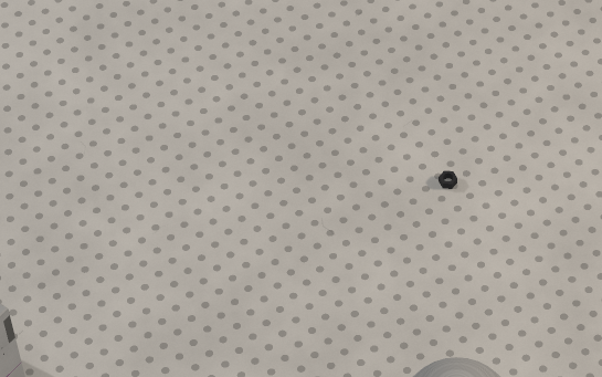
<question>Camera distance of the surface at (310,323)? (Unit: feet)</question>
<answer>4.9 feet.</answer>
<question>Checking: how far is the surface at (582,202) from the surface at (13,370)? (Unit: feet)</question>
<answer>1.1 feet.</answer>
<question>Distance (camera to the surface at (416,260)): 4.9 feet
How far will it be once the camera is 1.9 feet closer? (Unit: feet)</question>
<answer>3 feet.</answer>
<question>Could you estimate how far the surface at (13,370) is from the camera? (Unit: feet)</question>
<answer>4.7 feet.</answer>
